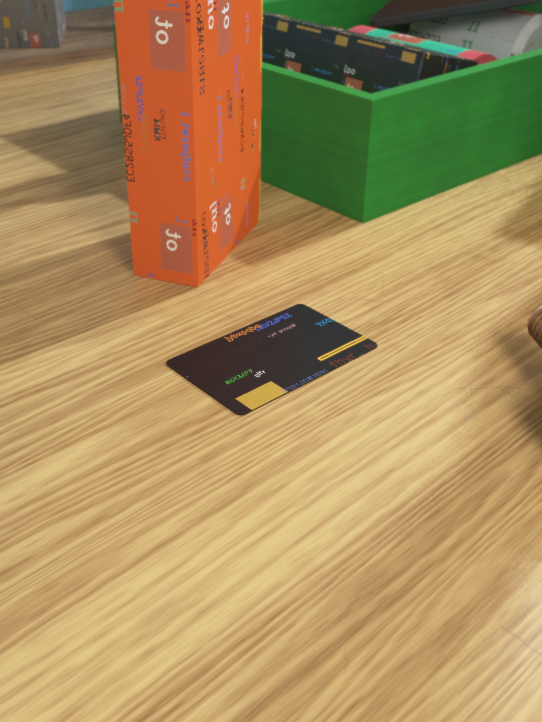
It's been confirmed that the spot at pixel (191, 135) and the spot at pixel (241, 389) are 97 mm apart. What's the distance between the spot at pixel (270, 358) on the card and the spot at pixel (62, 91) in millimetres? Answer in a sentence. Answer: I get 358 mm.
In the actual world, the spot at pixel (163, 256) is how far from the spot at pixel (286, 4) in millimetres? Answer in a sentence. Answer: It comes to 298 mm.
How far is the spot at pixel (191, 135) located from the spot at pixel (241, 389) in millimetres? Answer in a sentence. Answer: It comes to 97 mm.
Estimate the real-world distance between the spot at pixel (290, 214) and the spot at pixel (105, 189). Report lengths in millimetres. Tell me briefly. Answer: 96 mm
